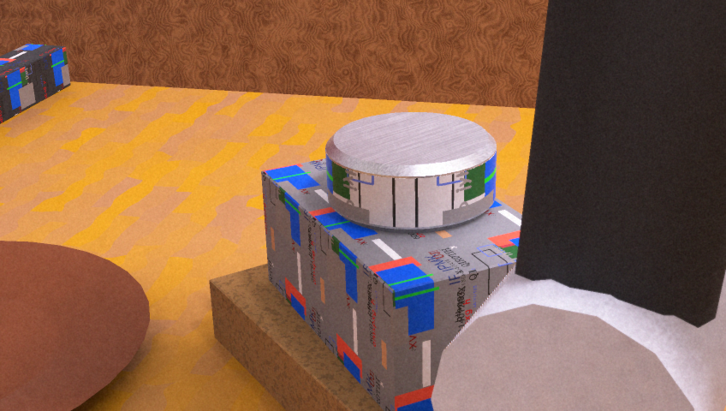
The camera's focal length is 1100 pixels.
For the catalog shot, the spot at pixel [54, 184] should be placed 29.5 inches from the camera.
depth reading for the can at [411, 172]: 20.1 inches
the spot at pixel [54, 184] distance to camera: 34.9 inches
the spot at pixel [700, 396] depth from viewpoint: 11.8 inches
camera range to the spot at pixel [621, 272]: 12 inches
